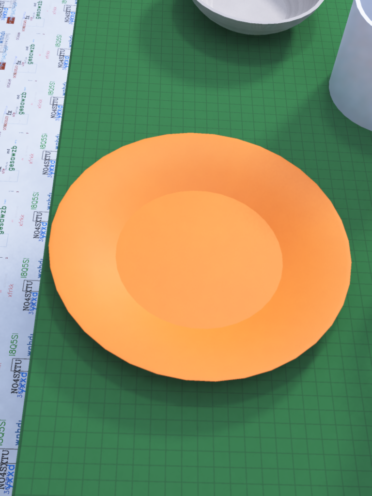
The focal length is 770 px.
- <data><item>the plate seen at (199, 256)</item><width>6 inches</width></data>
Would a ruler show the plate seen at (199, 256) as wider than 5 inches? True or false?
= True
